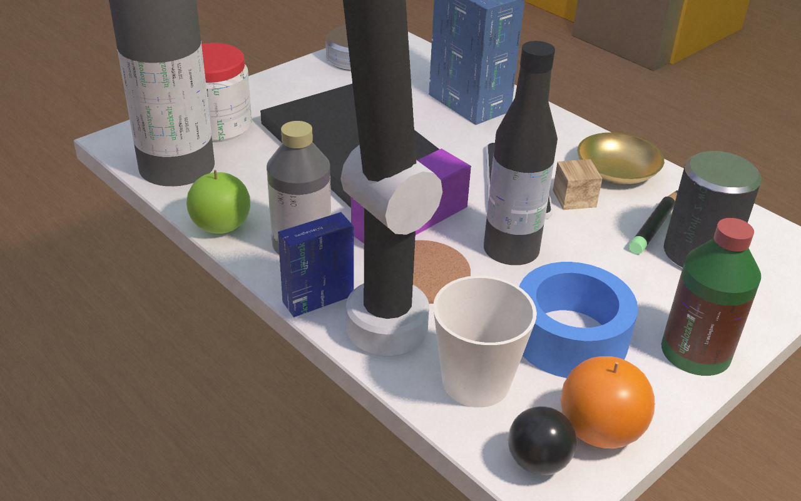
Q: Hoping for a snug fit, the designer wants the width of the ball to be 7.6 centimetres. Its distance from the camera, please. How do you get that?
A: Real size ≈ 5.3 cm
Opposite edges: (508, 440), (576, 440)
Size in the image = 576 − 508 = 68 px
Focal length ≈ 920 px
Depth = focal length × real size ÷ size in the image = 920 × 5.3 ÷ 68 = 71.7 cm
